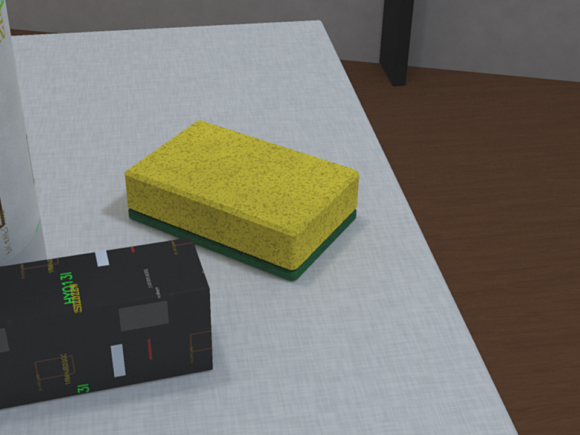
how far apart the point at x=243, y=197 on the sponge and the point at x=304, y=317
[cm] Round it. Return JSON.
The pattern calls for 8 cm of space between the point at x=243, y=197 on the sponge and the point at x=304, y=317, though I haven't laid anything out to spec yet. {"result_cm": 7}
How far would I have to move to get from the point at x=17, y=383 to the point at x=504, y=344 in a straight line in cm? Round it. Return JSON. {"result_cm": 143}
